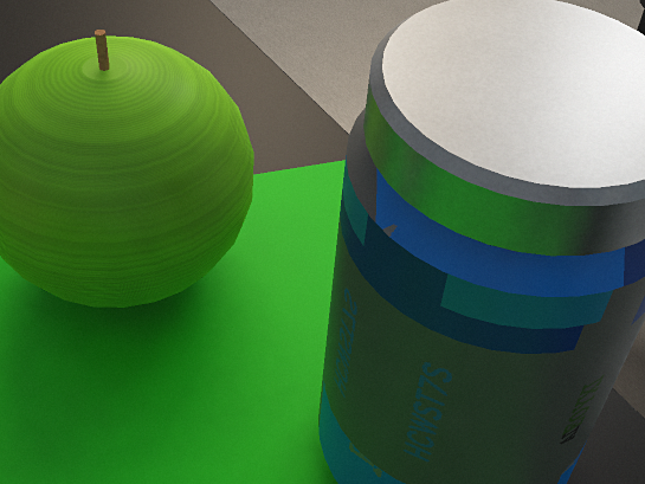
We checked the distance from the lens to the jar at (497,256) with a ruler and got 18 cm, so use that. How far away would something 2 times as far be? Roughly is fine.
36 cm

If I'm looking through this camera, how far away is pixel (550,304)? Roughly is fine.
18 cm

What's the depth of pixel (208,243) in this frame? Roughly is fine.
28 cm

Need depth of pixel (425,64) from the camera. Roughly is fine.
19 cm

